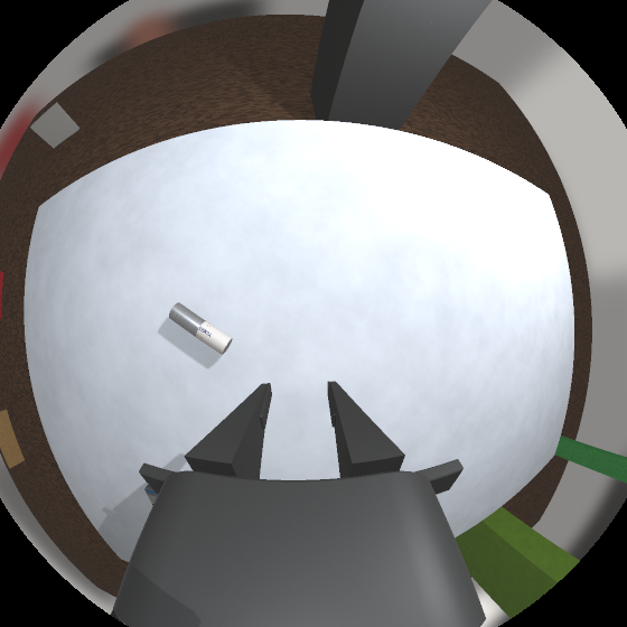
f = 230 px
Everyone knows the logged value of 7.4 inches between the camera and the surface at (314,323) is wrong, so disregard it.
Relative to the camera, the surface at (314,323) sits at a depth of 8.6 inches.
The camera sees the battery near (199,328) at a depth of 7.3 inches.
